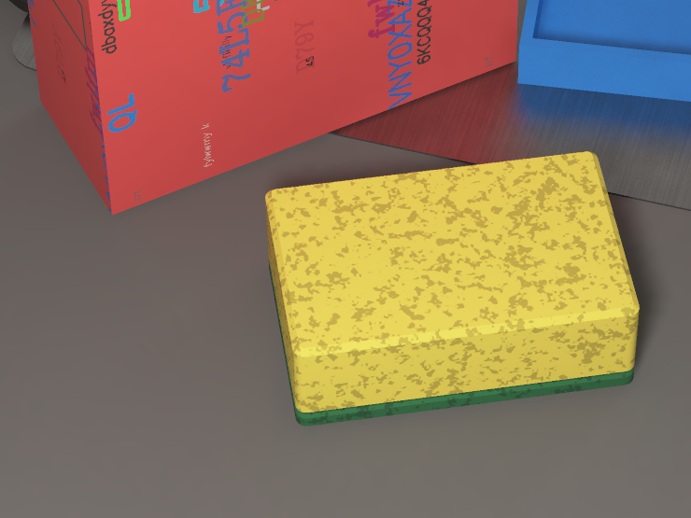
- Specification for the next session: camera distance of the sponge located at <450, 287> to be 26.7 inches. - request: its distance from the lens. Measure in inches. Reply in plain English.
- Depth: 38 inches.
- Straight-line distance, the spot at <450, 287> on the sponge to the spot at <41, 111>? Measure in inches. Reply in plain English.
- 7.3 inches
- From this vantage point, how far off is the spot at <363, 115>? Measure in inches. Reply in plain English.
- 41.8 inches.
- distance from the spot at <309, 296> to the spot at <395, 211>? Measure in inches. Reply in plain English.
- About 1.8 inches.
